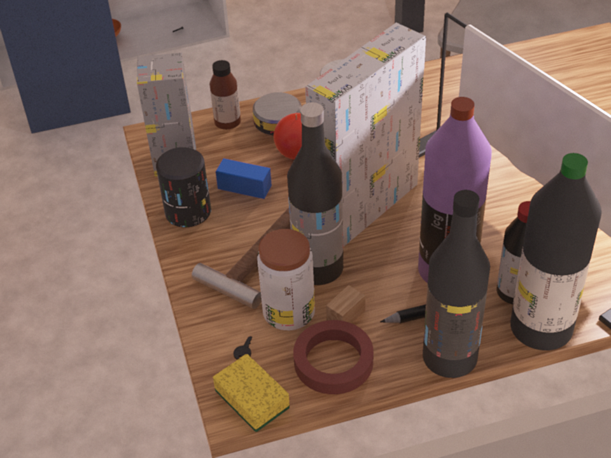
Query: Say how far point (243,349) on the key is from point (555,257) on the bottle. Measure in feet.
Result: Somewhere around 1.5 feet.
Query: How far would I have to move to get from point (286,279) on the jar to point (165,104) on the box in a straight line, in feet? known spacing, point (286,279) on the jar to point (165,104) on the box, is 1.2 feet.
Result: That's given as 1.2 feet.
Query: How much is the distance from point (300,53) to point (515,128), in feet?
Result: I get 6.3 feet.
